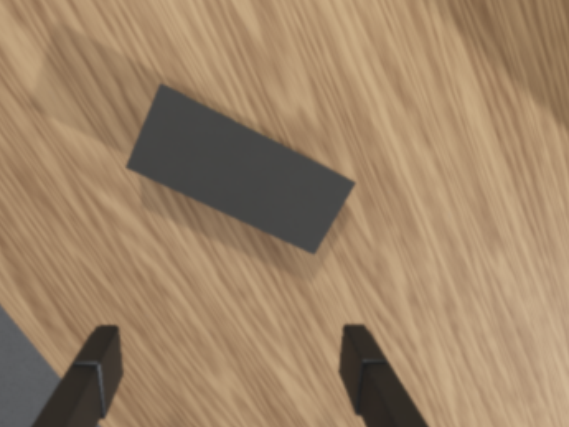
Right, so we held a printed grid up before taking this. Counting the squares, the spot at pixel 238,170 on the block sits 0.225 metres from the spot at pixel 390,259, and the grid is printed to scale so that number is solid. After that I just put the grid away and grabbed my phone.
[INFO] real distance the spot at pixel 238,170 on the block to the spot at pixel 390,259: 0.225 metres.
